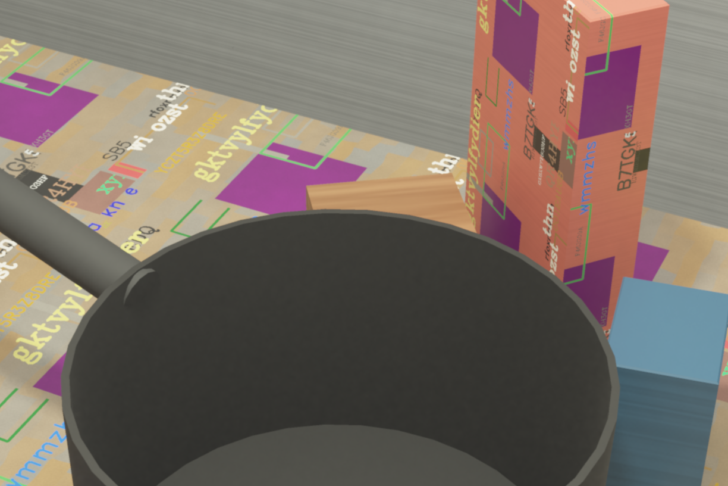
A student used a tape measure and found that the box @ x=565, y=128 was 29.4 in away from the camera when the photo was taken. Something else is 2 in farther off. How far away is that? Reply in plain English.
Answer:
It works out to 31.4 in.
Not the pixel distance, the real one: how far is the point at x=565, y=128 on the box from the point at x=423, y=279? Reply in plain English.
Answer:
3.6 in
